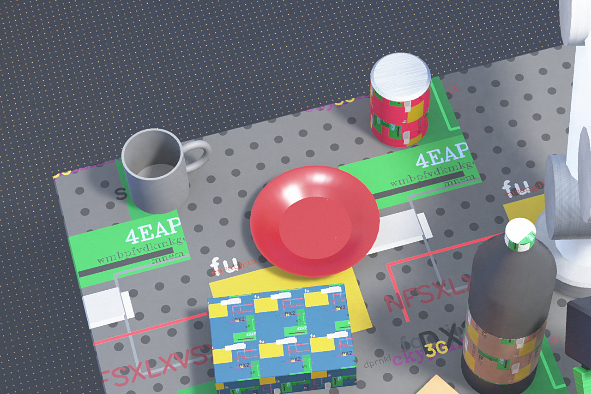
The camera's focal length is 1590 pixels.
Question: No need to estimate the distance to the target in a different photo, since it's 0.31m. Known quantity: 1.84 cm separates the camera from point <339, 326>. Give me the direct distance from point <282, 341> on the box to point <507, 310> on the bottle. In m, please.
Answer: Roughly 0.3m

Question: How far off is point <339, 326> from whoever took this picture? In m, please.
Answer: About 1.84m, going by the photo. Is 1.84 cm a typo?

